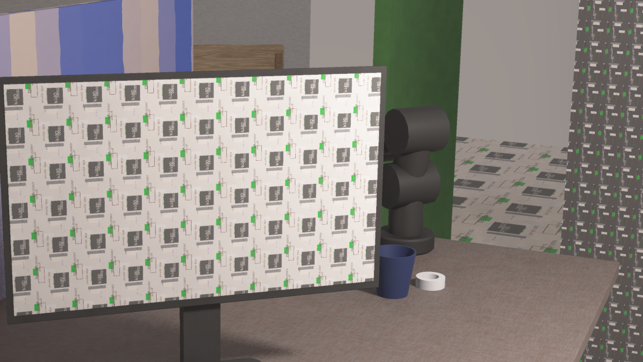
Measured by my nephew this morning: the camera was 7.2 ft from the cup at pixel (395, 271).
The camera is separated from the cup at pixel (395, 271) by 7.2 ft.
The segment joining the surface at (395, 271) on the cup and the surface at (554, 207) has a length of 11.7 ft.
